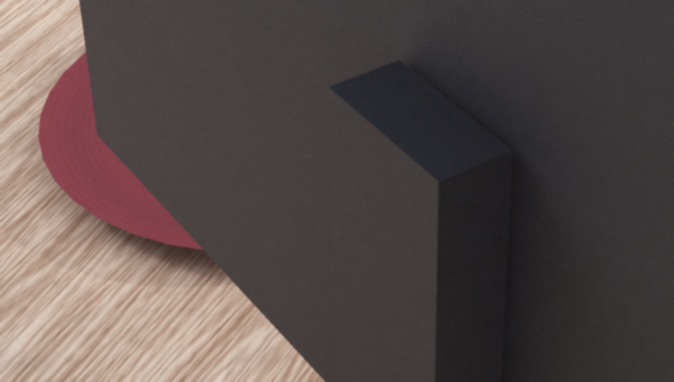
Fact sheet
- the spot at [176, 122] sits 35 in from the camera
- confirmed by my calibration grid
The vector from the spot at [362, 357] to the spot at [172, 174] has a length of 10 in.
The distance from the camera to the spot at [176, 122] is 35 in.
